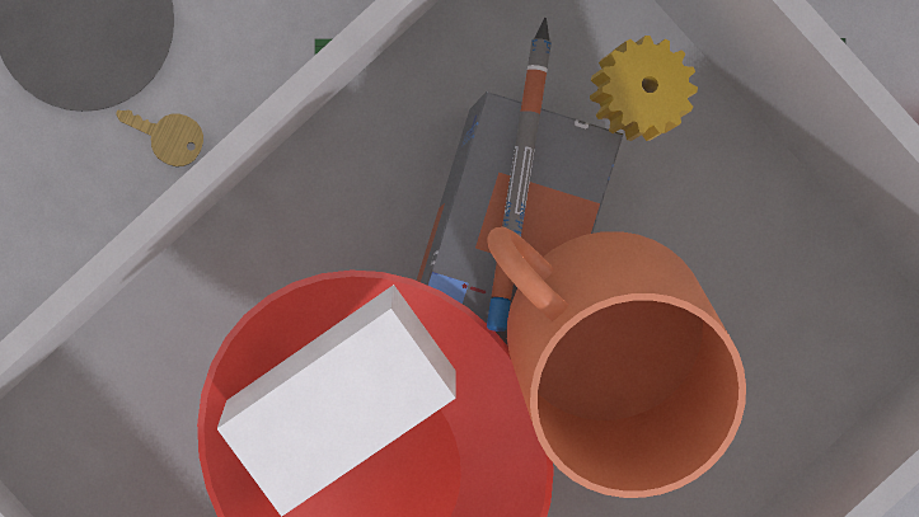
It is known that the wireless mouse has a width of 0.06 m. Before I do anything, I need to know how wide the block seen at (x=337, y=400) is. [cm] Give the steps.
Distance from the camera ~ 122.6 cm
Edges: (301, 349), (373, 453)
Size in pixels = sqrt((373 - 301)**2 + (453 - 349)**2) = 126 px
Focal length ~ 2970 px
Real size = distance from the camera * size in pixels / focal length = 122.6 * 126 / 2970 = 5.2 cm
